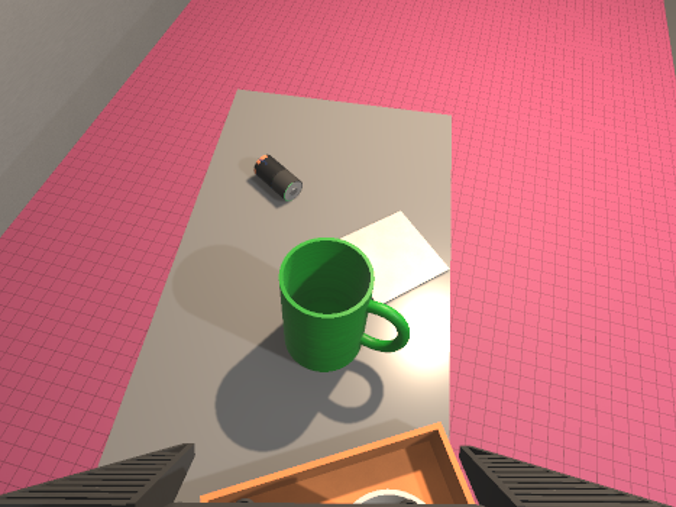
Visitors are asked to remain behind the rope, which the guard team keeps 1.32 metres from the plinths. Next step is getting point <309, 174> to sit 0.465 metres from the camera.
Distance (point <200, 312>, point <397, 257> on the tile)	0.194 metres
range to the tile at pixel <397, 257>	0.499 metres
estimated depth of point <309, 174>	0.562 metres
